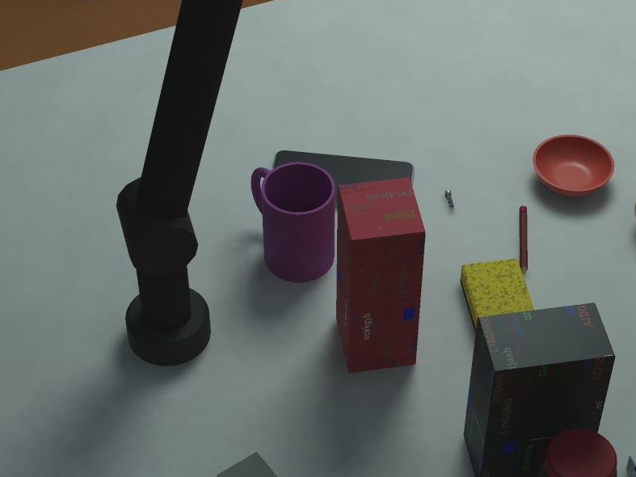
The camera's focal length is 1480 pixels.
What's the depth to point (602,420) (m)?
approx. 1.39 m

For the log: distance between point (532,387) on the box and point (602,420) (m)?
approx. 0.18 m

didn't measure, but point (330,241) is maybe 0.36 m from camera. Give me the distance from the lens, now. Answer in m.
approx. 1.49 m

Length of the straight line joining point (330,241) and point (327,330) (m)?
approx. 0.09 m

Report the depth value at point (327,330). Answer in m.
approx. 1.47 m

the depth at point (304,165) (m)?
approx. 1.49 m

